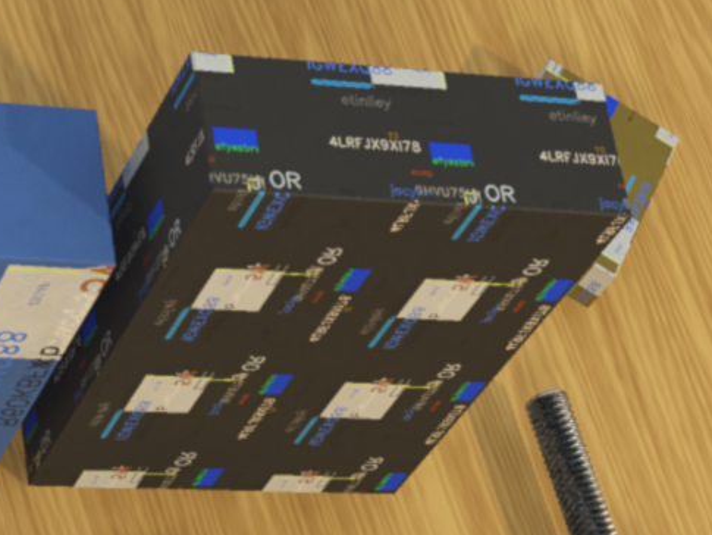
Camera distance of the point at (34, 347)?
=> Close to 1091 mm.
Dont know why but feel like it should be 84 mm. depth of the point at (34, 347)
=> I'd say 1091 mm.
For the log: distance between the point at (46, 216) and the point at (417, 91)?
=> It's about 142 mm.
